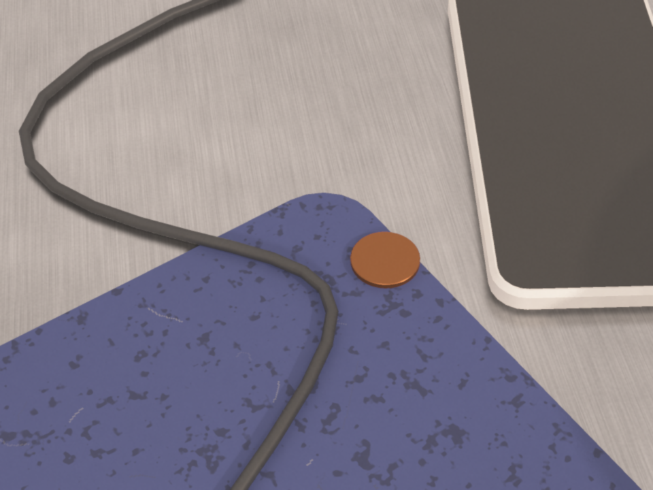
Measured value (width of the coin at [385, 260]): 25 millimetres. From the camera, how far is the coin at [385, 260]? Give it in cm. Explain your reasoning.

Real size = 2.5 cm (as stated)
Opposite edges: (350, 259), (420, 259)
Size in the image = 420 - 350 = 70 px
Focal length ≈ 1120 px
Distance = focal length × real size / size in the image = 1120 × 2.5 / 70 = 40.0 cm
